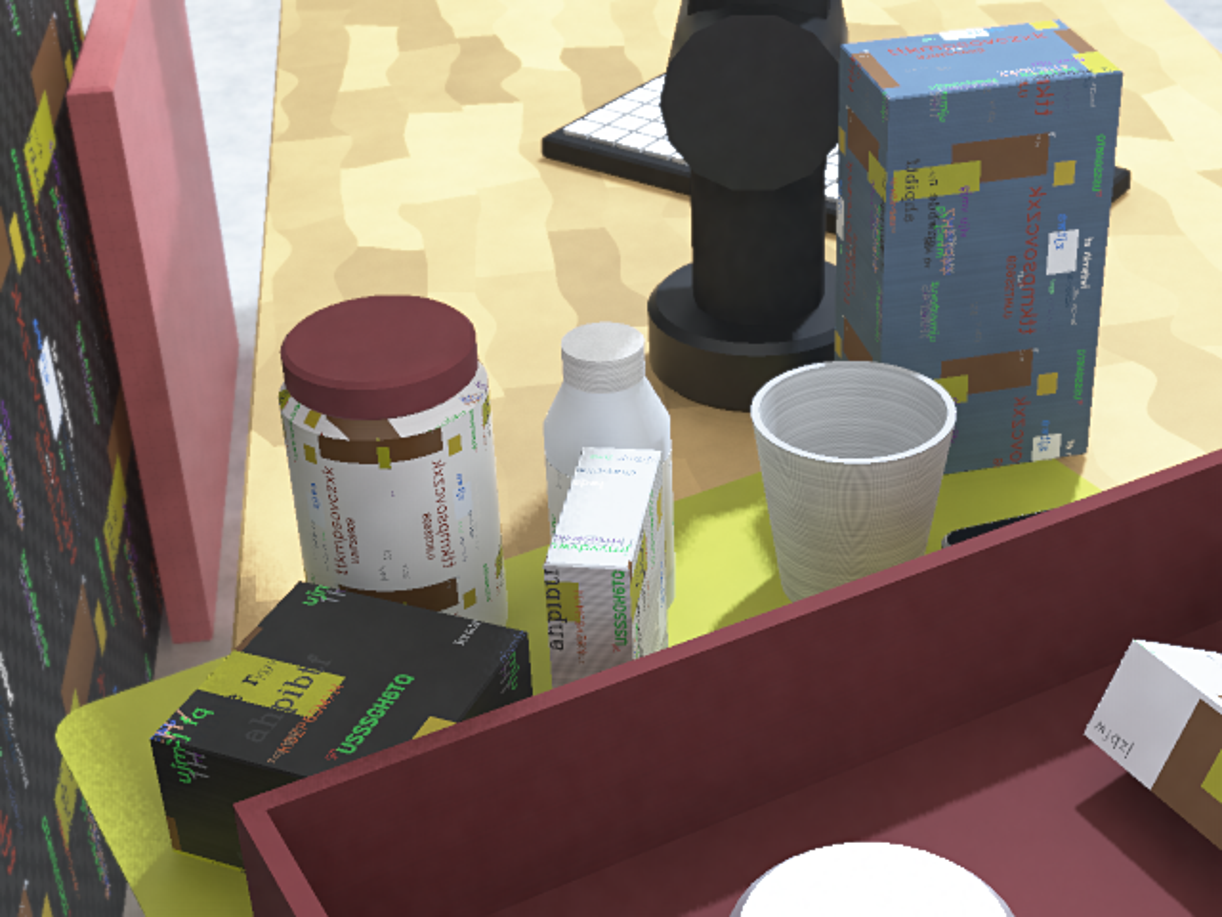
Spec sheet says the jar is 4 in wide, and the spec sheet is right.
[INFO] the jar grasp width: 4 in
